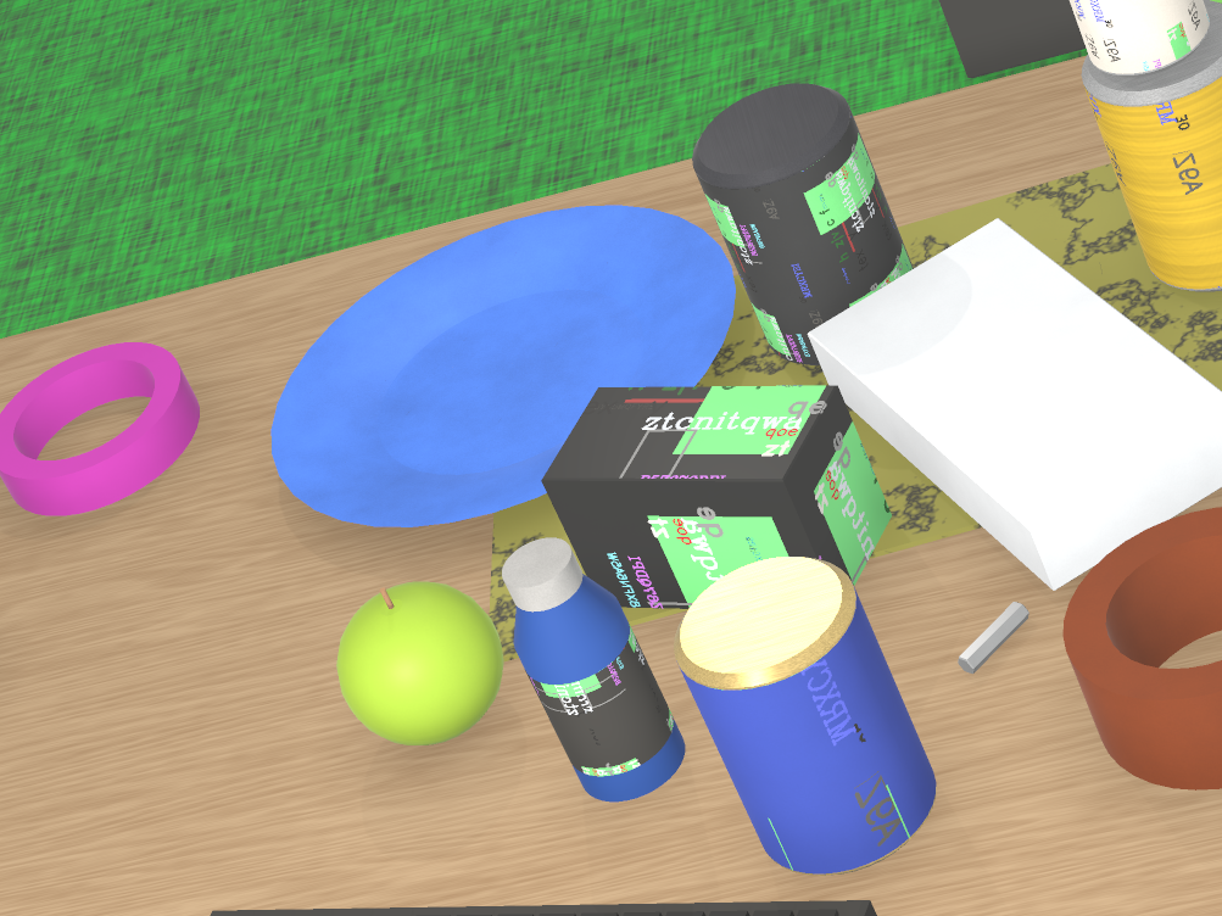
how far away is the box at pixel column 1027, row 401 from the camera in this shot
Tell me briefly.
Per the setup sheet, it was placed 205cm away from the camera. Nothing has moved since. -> 205cm, as you mentioned.
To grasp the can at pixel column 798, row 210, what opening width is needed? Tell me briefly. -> 8cm
